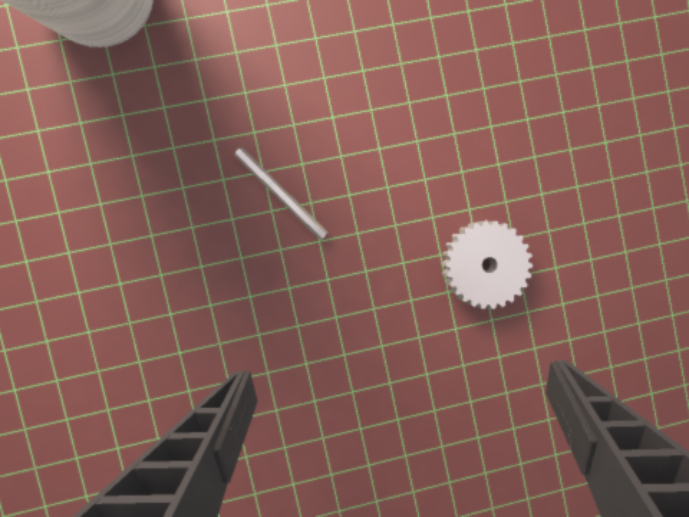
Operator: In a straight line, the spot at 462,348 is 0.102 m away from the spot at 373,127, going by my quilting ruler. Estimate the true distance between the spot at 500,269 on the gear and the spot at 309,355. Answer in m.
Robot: Straight line: 0.088 m.
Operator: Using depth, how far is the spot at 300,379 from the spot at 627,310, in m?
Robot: It comes to 0.148 m.
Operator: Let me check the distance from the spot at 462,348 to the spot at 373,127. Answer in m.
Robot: 0.102 m, going by the figure you gave.
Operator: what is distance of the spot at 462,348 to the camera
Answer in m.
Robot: 0.186 m from the camera.
